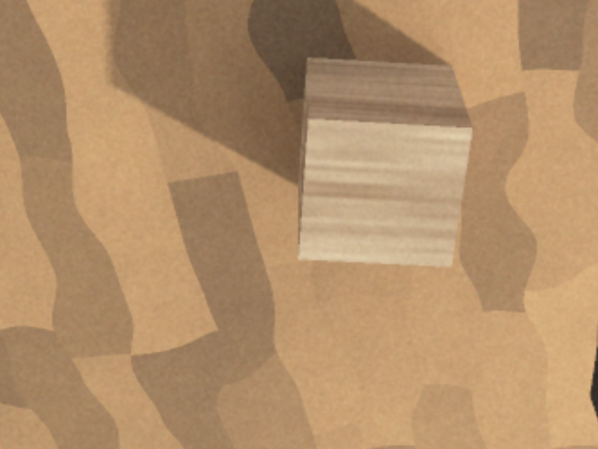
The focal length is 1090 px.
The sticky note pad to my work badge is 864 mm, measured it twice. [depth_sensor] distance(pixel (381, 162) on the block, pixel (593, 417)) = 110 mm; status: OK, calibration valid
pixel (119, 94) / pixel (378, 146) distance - 61 mm
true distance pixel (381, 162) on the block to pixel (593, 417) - 110 mm
